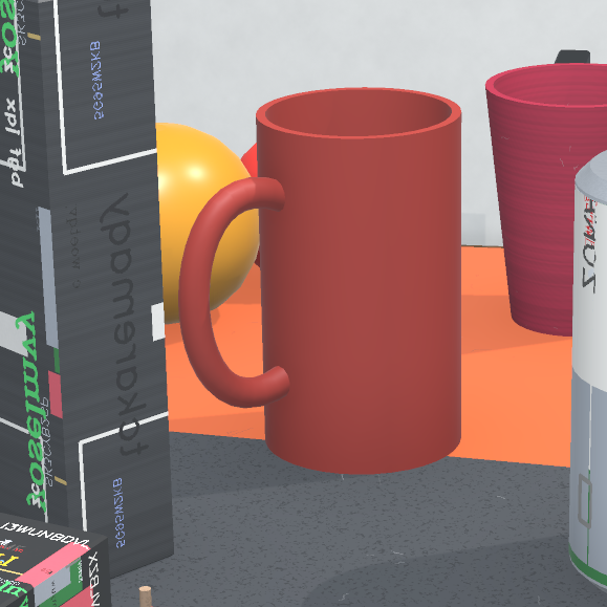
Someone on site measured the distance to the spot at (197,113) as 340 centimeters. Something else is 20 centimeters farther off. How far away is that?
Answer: 360 centimeters.
